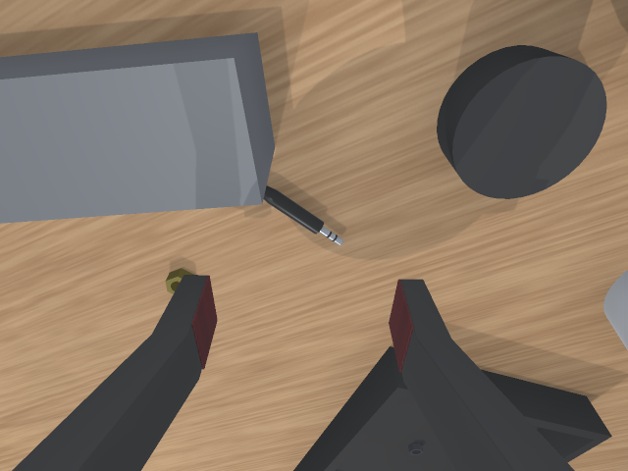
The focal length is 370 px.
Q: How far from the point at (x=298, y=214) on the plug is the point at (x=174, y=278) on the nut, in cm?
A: around 7.4 cm
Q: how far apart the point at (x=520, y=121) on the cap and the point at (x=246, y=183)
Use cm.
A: around 9.4 cm
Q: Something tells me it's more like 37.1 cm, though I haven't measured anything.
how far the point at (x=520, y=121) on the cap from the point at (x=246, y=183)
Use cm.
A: around 9.4 cm
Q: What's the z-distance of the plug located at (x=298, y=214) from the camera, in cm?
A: around 16.4 cm
